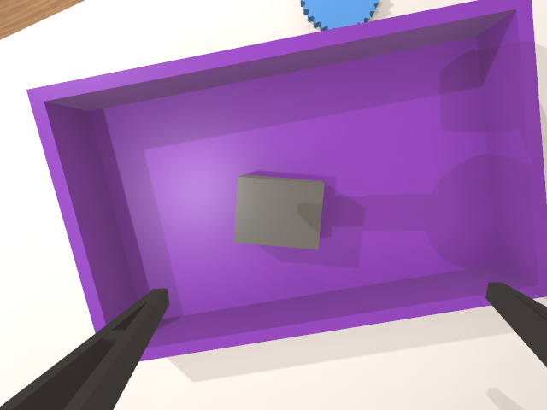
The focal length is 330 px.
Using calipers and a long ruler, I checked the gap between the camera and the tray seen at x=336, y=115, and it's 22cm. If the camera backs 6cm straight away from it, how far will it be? 28cm
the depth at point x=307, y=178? about 23cm
